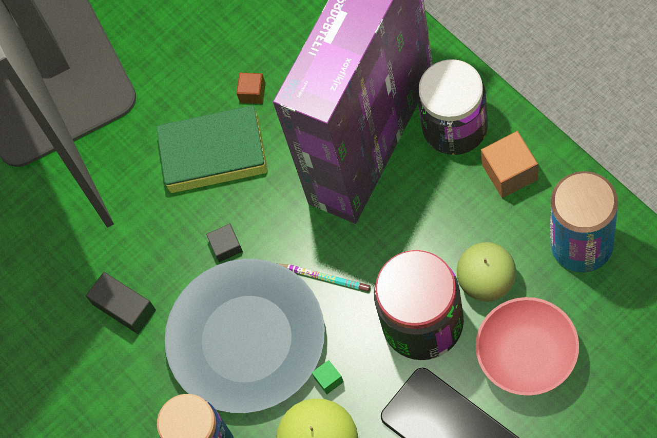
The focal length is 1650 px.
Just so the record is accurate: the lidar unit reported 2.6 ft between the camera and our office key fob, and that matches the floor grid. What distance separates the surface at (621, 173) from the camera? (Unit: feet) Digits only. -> 8.2
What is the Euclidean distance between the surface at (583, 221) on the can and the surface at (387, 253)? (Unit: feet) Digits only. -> 0.8
